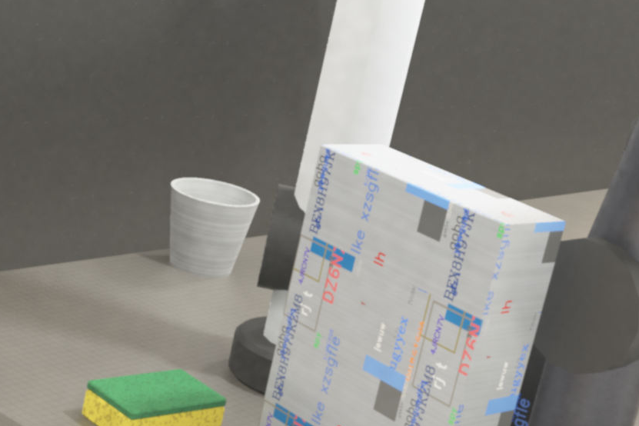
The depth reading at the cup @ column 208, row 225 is 1.379 meters.
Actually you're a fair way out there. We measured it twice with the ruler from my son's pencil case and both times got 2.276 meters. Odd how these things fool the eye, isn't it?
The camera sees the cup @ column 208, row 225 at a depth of 2.276 meters.
